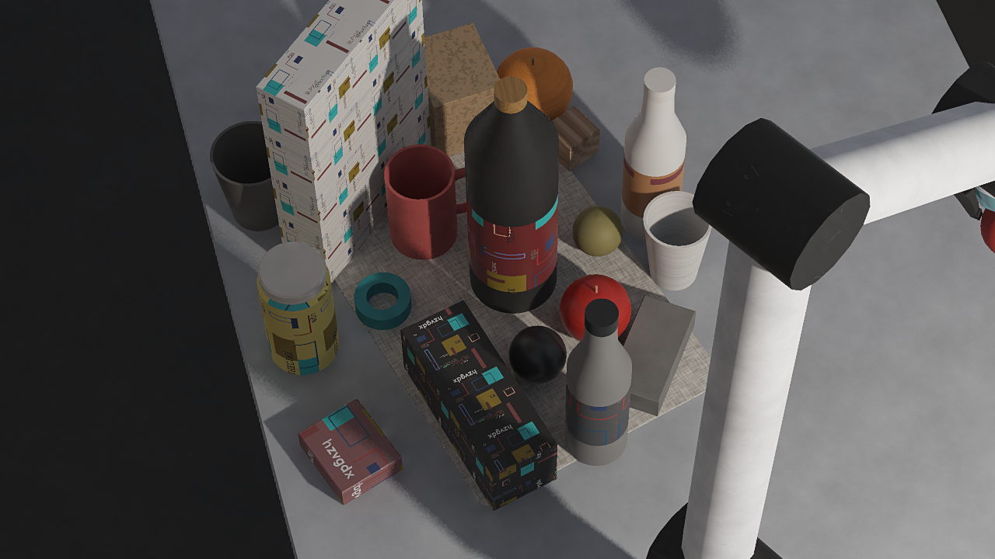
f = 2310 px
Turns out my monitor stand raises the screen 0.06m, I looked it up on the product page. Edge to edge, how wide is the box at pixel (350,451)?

0.07m

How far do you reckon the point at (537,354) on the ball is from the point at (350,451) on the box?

0.2m

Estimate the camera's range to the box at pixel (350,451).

2.2m

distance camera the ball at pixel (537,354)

2.22m

